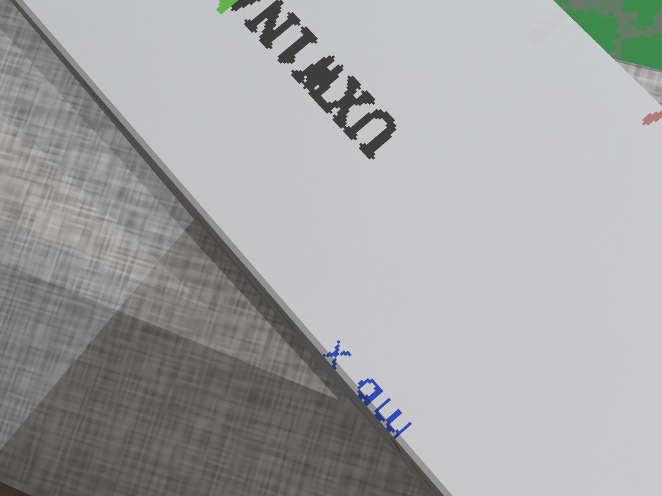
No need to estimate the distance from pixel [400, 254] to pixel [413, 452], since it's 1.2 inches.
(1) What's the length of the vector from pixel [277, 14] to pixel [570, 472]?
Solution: 3.4 inches
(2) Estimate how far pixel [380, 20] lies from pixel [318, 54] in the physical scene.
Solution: 0.5 inches
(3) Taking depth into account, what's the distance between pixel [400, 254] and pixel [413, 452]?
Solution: 1.2 inches
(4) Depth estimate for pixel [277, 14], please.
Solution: 7.2 inches
